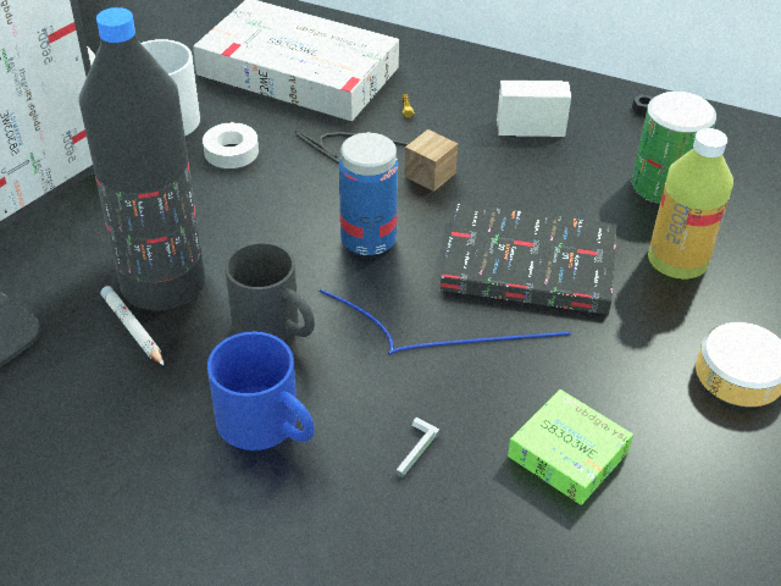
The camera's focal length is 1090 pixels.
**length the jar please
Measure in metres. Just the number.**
0.13

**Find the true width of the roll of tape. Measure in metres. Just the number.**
0.061

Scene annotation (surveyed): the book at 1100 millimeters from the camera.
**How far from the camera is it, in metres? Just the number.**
1.1

